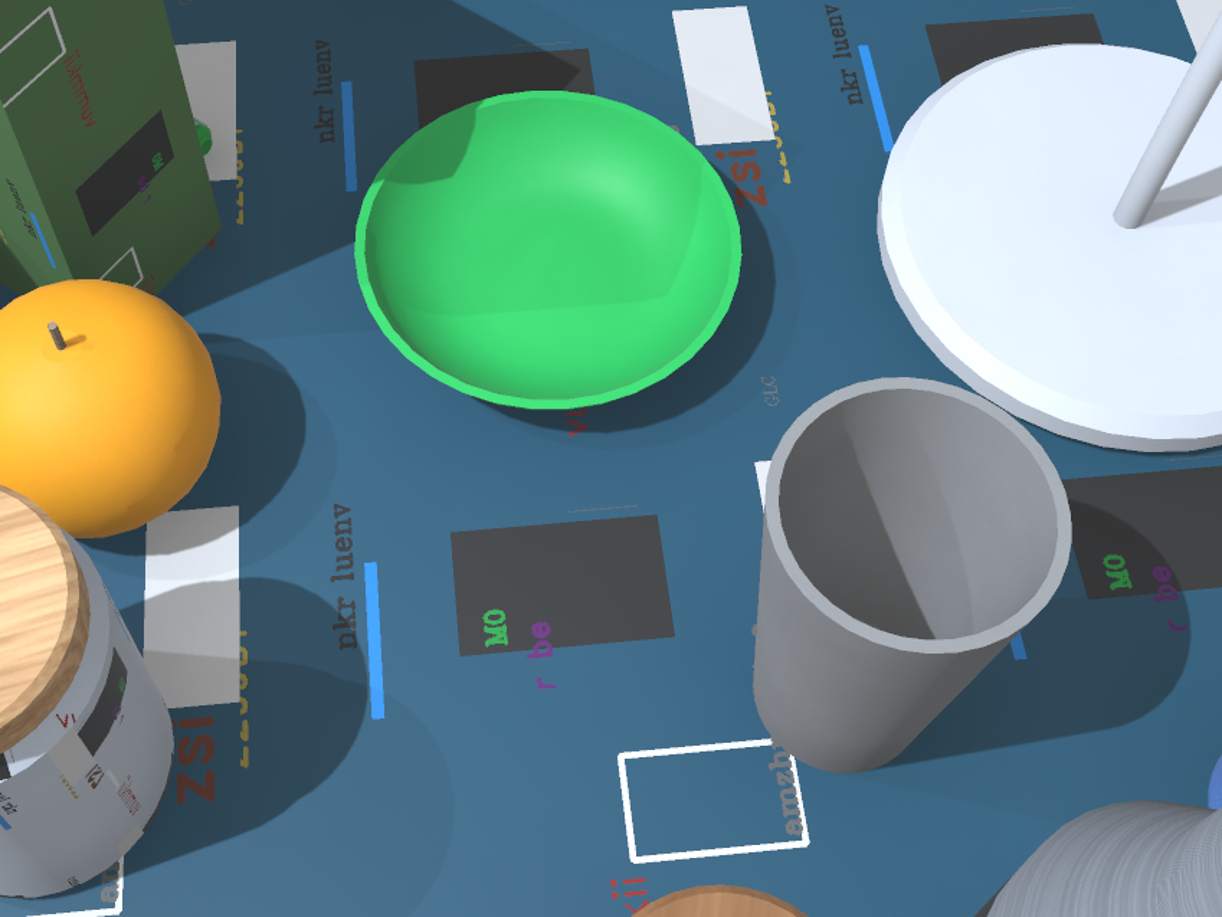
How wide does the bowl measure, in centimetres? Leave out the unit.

11.6

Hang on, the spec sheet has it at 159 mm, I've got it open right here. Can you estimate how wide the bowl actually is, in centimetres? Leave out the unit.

15.9

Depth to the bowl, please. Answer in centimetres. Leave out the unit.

74.4

